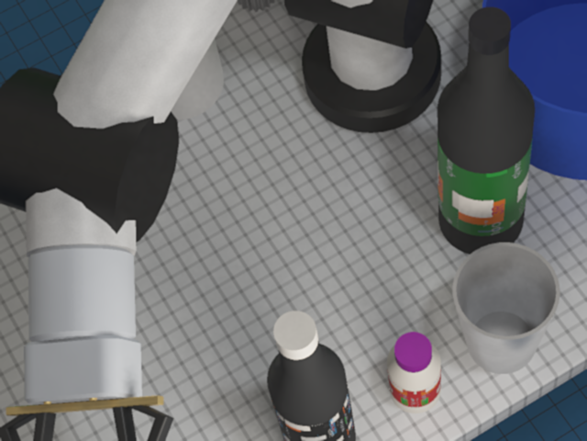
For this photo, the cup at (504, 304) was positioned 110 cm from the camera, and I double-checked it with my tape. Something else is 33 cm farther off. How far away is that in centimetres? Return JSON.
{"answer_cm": 143}
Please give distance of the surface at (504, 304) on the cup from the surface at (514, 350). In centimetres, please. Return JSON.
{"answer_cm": 7.7}
